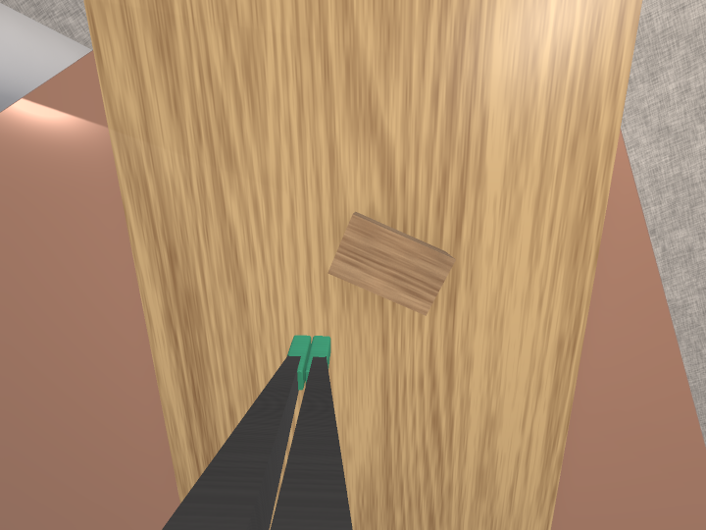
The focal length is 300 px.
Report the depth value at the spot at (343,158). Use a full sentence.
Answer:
Relative to the camera, the spot at (343,158) sits at a depth of 0.198 m.
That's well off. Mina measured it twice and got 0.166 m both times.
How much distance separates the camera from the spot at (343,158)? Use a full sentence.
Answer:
The spot at (343,158) sits 0.166 m from the camera.
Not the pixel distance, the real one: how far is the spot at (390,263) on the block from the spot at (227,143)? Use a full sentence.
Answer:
Measured point to point, the spot at (390,263) on the block and the spot at (227,143) are 0.114 m apart.
